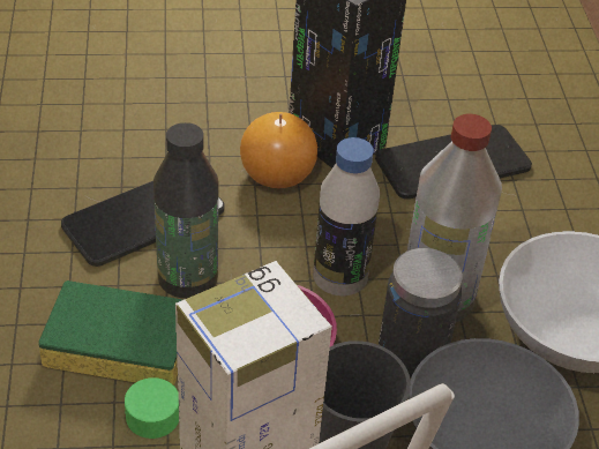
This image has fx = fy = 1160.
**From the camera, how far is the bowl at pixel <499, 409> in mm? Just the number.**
957

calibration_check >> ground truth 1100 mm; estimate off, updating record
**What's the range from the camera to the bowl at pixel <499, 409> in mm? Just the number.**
1100

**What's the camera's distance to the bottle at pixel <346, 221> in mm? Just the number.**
1123

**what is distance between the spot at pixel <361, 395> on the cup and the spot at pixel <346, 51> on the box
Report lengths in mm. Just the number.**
372

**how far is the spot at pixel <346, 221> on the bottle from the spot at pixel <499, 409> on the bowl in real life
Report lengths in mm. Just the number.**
229

